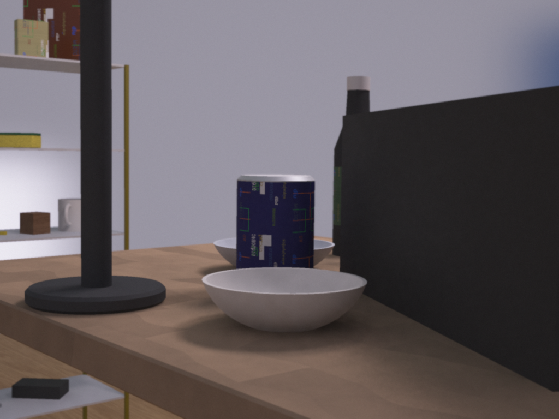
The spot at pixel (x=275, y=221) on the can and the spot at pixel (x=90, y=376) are 237 cm apart.
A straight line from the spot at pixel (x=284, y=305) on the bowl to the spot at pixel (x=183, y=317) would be 11.3 cm long.
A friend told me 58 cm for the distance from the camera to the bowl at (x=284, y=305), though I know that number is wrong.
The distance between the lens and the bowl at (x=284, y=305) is 53.9 cm.
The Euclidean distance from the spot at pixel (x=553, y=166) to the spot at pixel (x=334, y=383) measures 17.3 cm.
